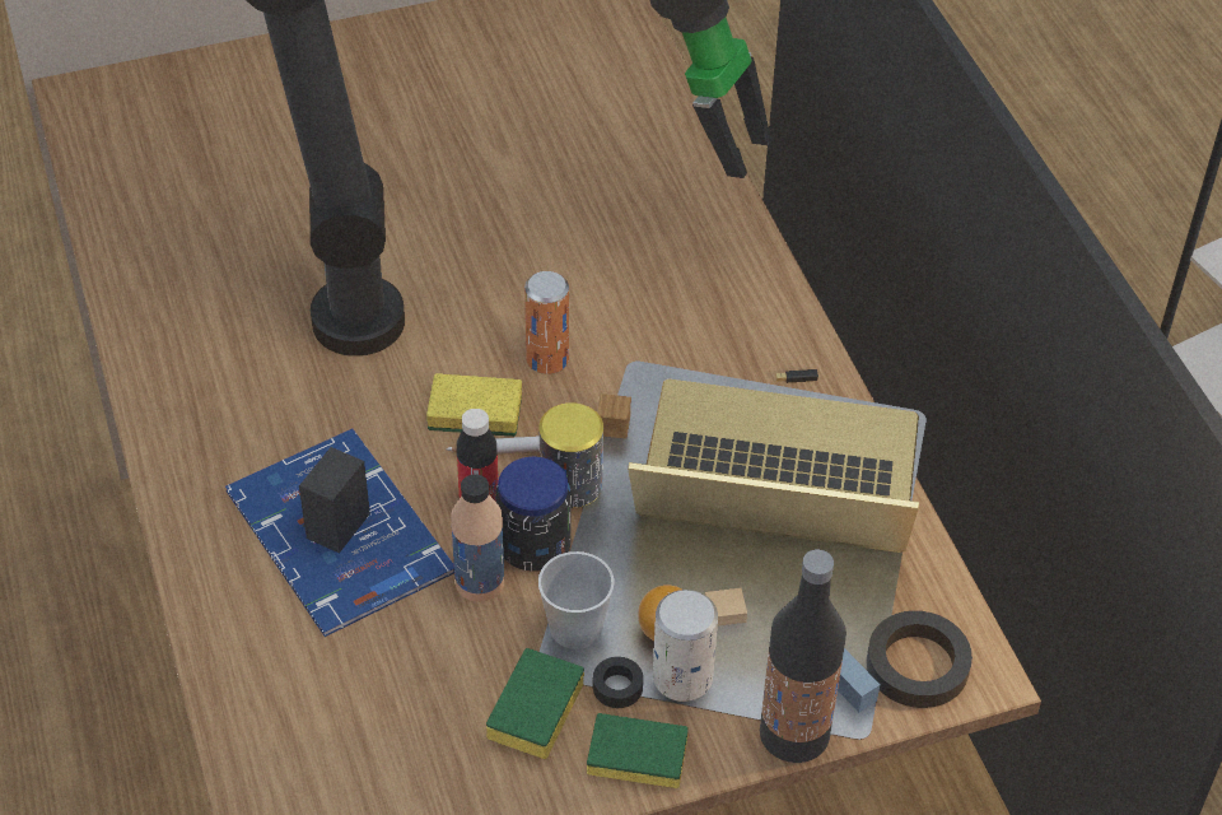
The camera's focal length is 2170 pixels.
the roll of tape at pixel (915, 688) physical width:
0.4 ft.
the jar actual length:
0.4 ft.
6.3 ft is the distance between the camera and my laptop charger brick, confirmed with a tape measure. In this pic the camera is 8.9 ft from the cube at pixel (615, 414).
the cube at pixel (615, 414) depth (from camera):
8.9 ft.
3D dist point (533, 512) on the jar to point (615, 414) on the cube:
0.8 ft.
